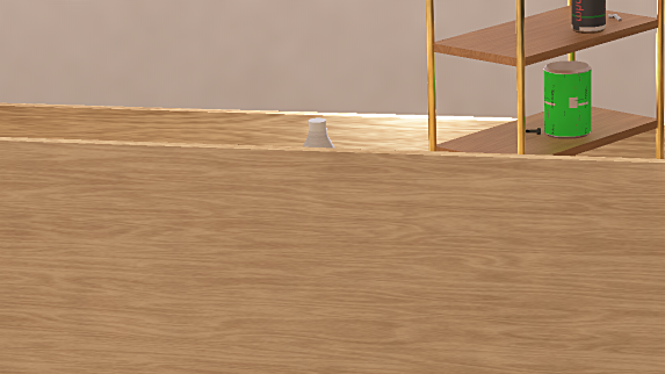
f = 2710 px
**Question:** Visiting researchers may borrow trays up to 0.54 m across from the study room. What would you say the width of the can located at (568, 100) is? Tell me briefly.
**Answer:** 0.07 m wide.

